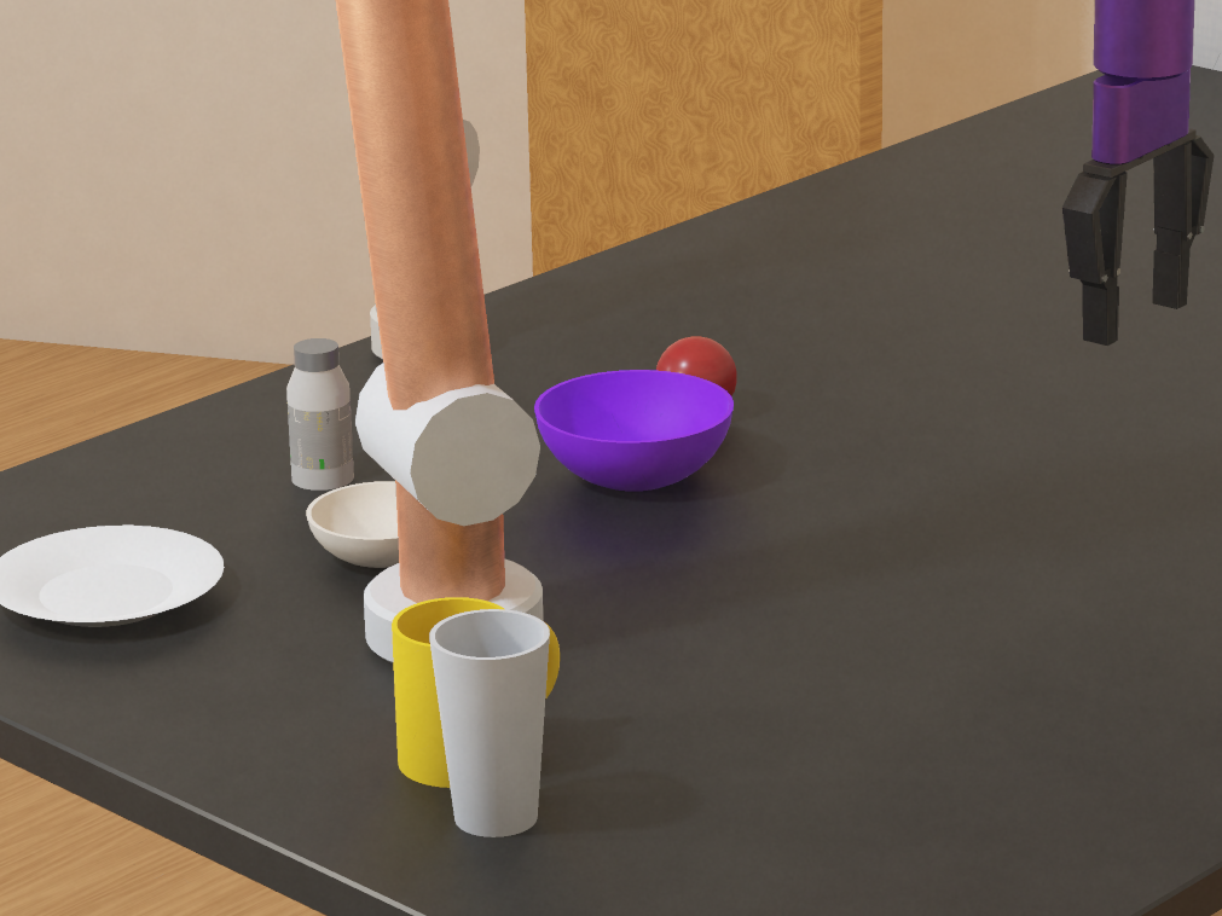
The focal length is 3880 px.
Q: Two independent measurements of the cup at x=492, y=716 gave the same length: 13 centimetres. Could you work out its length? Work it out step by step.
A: Physical size = 13.0 cm (from the question)
Answer: 13.0 cm
